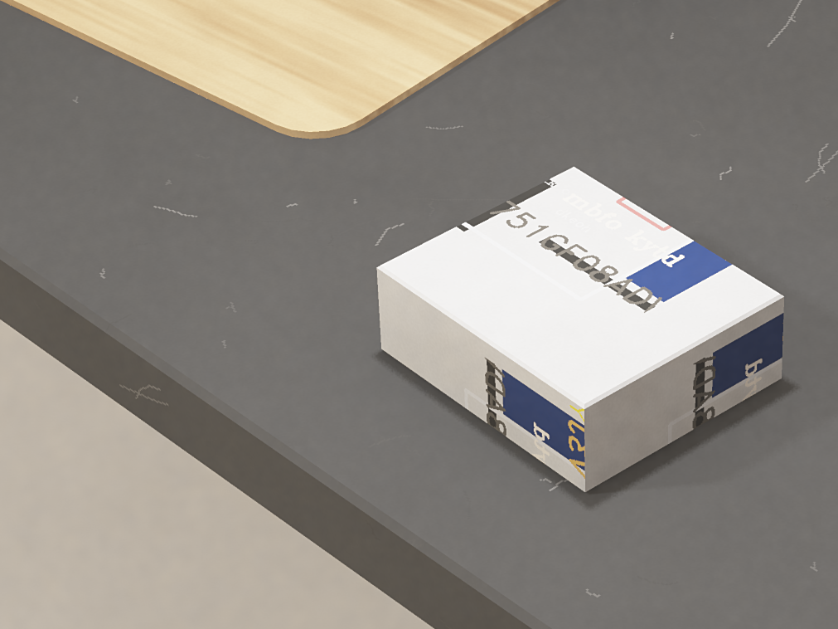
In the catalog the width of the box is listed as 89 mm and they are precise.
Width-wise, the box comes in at 89 mm.
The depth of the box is 859 mm.
